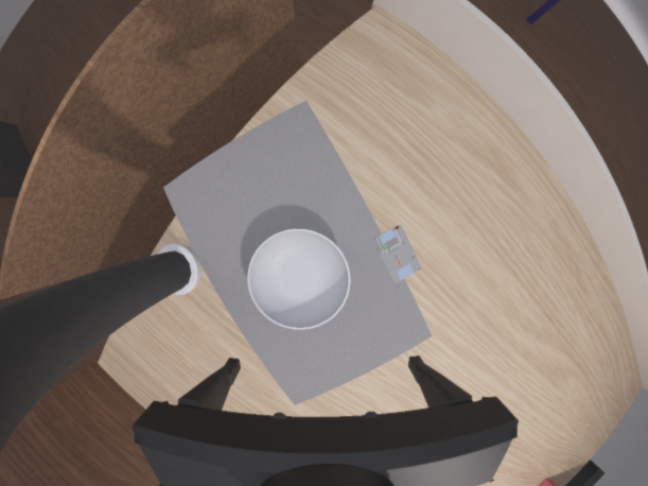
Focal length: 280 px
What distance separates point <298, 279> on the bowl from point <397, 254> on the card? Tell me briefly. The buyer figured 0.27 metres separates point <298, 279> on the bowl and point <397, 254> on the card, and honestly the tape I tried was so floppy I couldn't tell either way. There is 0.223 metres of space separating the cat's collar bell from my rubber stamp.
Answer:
Straight-line distance, point <298, 279> on the bowl to point <397, 254> on the card: 0.169 metres.
